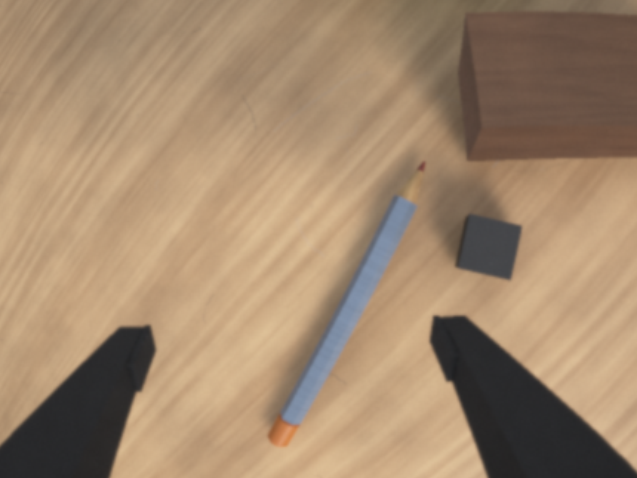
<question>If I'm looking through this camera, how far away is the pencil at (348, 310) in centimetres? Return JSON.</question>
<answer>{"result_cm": 17.7}</answer>
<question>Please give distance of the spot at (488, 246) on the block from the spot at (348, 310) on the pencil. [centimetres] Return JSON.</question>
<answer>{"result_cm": 5.8}</answer>
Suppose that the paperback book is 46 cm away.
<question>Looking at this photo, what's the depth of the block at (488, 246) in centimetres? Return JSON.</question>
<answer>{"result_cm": 15.5}</answer>
